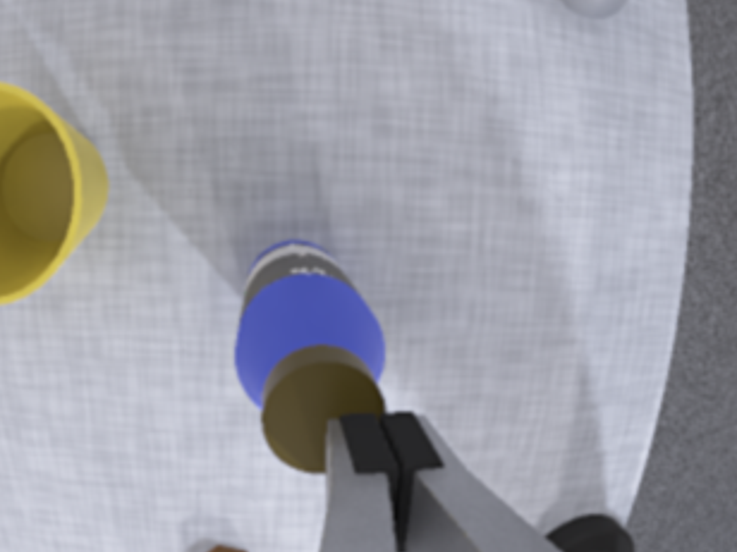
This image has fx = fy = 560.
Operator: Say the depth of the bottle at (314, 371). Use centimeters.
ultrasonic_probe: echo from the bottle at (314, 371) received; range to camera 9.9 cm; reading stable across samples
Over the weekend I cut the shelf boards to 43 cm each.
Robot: 9.9 centimeters
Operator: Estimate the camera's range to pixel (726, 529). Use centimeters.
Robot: 103.9 centimeters
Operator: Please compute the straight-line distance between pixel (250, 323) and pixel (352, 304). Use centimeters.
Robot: 2.5 centimeters
